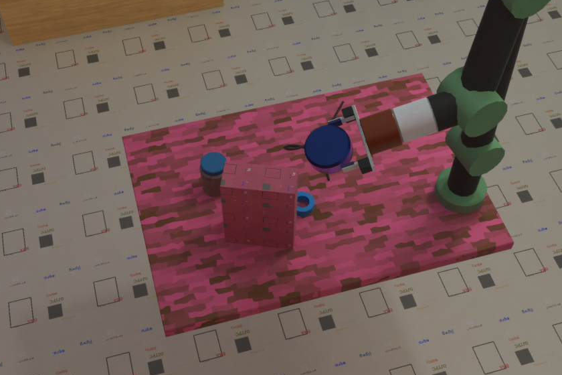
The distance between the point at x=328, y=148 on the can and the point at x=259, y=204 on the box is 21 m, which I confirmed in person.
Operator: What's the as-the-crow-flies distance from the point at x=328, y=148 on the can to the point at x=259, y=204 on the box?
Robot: Roughly 0.24 m. The 21 m figure must have the wrong number or unit.
